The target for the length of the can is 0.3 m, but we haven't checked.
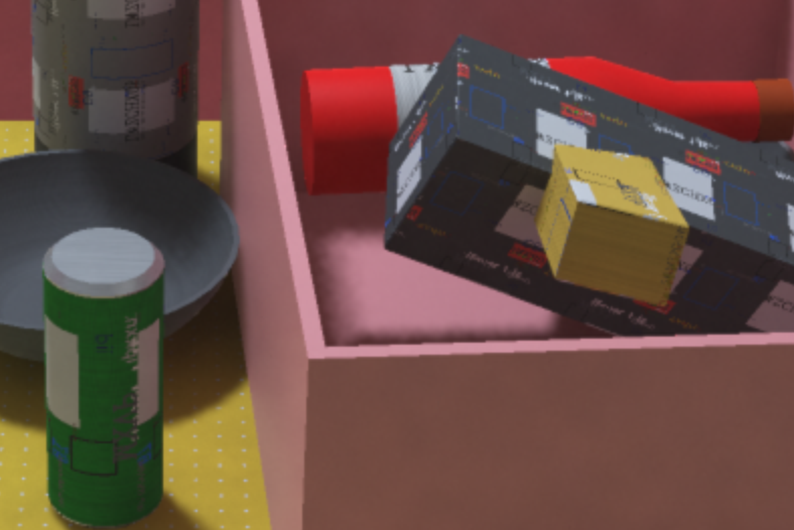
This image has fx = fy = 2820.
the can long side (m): 0.14
